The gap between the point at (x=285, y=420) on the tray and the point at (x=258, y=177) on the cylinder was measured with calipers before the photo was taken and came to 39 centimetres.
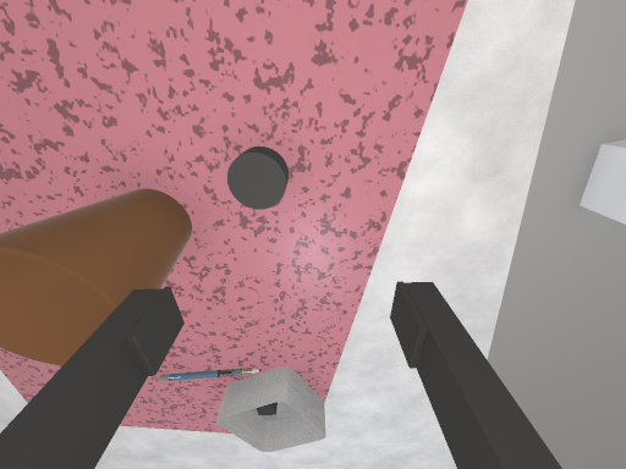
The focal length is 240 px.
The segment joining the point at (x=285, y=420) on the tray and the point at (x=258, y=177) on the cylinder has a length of 39 centimetres.
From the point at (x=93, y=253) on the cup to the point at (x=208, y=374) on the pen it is 27 centimetres.
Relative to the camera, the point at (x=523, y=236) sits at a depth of 98 centimetres.
